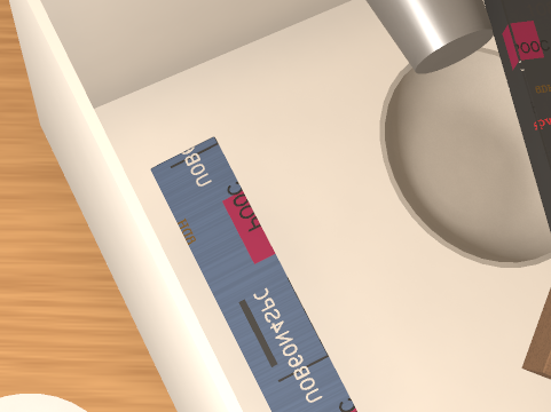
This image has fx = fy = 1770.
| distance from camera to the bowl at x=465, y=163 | 962 mm |
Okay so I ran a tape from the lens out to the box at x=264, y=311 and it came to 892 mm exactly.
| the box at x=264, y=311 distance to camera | 892 mm |
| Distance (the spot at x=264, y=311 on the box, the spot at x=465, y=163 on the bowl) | 150 mm |
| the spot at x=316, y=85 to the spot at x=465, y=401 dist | 210 mm |
